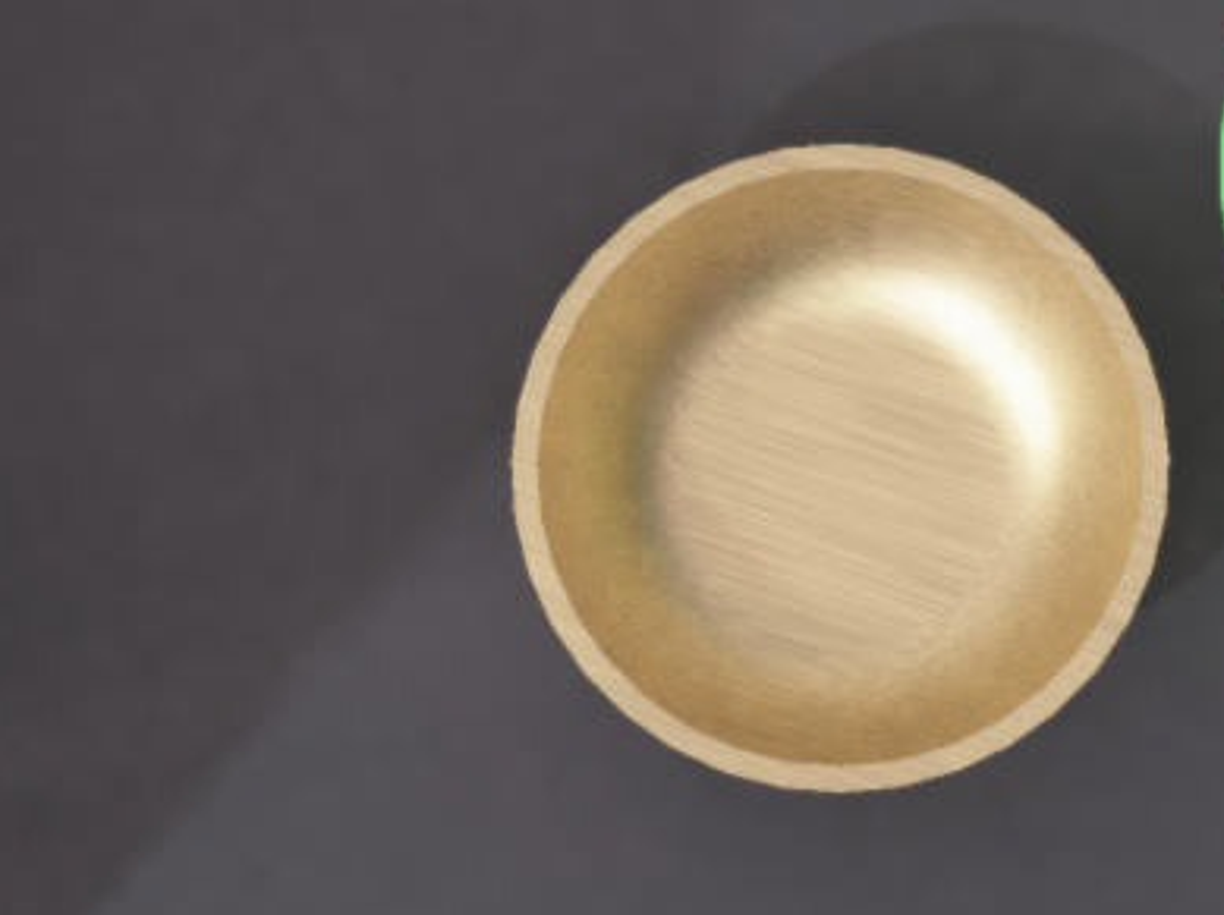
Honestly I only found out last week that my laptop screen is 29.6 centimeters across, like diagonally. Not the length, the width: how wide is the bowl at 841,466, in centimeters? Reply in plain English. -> That'd be about 7.9 centimeters.
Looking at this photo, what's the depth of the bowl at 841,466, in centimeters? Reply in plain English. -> 41.7 centimeters, roughly.
